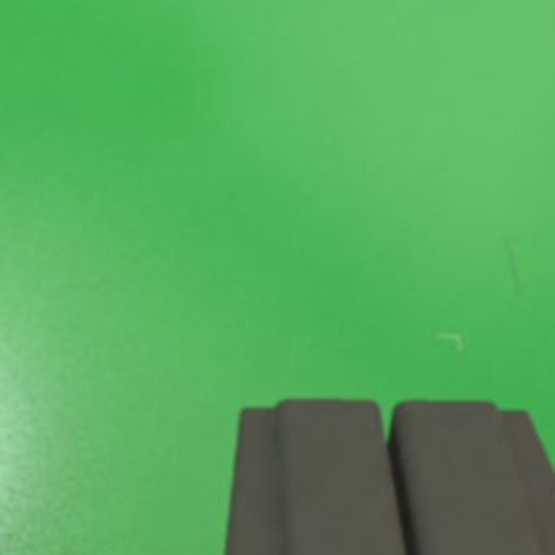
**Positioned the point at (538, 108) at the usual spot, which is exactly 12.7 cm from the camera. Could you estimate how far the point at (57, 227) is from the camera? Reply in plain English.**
11.6 cm.

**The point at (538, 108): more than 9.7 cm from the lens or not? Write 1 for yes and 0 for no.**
1

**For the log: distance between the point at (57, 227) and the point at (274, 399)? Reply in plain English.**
3.8 cm

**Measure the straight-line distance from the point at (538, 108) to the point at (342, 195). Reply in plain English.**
It comes to 2.6 cm.

